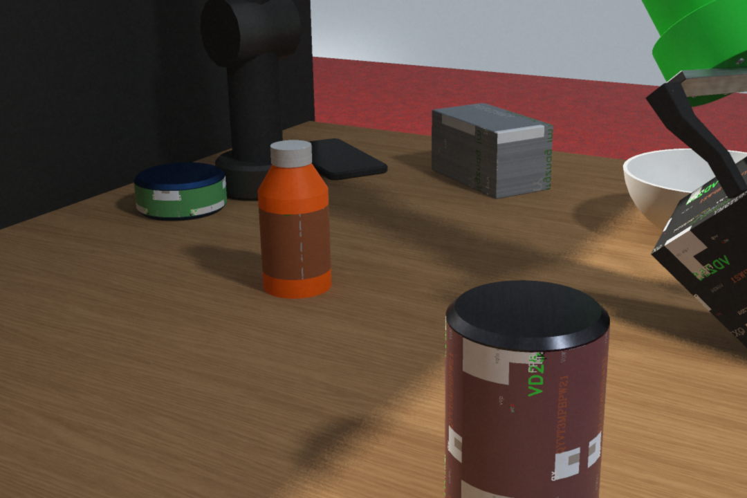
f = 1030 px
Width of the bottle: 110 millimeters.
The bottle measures 110 millimeters across.
